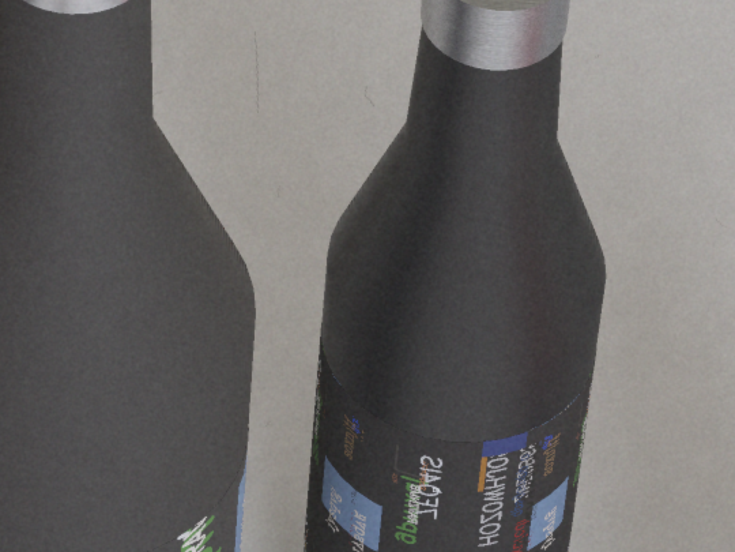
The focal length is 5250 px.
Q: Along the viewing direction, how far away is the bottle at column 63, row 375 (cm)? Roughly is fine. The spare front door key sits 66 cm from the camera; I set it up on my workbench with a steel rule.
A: 102 cm.
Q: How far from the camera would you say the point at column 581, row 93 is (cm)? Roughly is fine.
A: 135 cm.
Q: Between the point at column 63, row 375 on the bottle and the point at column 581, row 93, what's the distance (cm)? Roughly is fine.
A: 36 cm.
